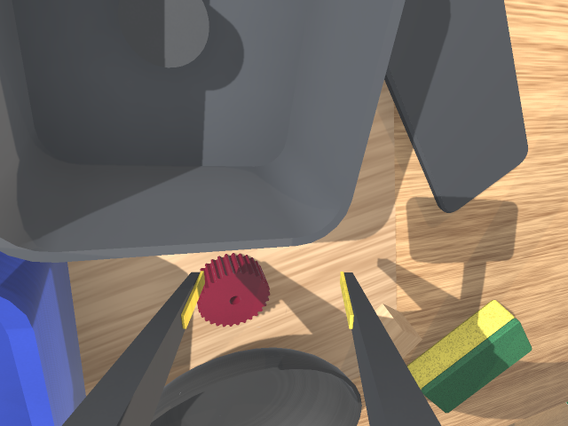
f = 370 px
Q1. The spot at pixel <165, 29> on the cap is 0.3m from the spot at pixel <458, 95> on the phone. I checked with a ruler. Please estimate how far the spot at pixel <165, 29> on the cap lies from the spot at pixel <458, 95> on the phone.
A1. 0.3m.

